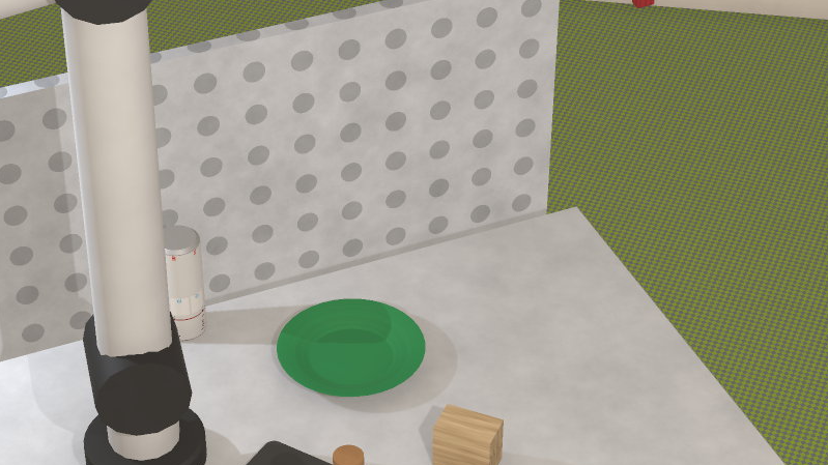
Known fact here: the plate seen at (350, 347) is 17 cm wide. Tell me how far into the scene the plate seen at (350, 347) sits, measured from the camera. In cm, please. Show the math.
Actual size = 17.0 cm (as stated)
Edge pixels: (277, 347), (424, 347)
Size in pixels = 424 - 277 = 147 px
Focal length ≈ 2120 px
Depth = focal length * actual size / size in pixels = 2120 * 17.0 / 147 = 245.2 cm
